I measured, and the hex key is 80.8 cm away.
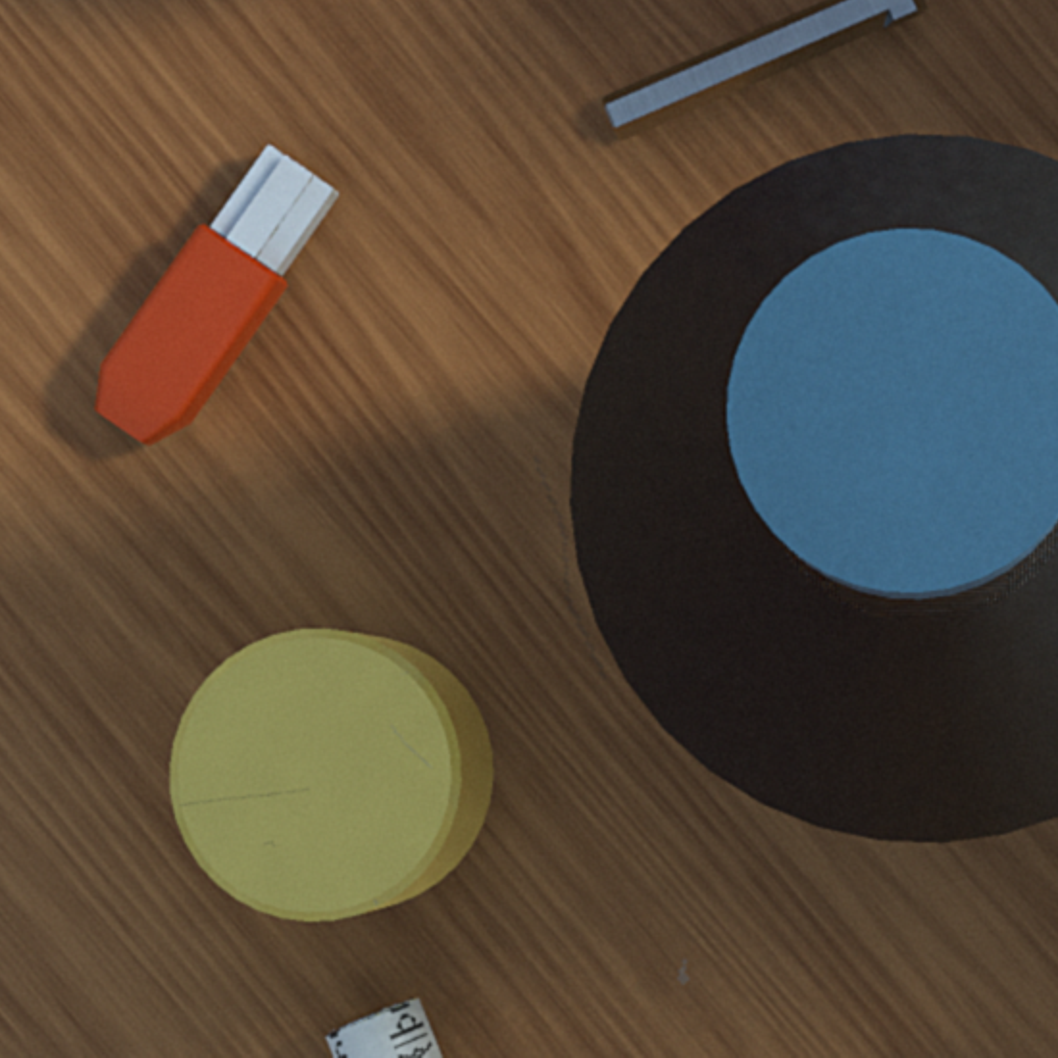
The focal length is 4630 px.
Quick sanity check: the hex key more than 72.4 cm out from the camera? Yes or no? Yes
